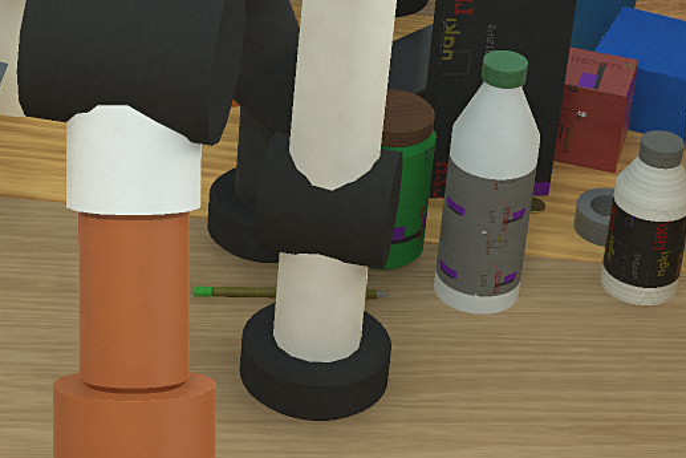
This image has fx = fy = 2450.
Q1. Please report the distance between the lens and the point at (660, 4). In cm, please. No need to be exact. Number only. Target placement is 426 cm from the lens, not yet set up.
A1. 361

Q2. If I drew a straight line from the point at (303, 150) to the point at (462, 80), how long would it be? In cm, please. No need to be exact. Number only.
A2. 29

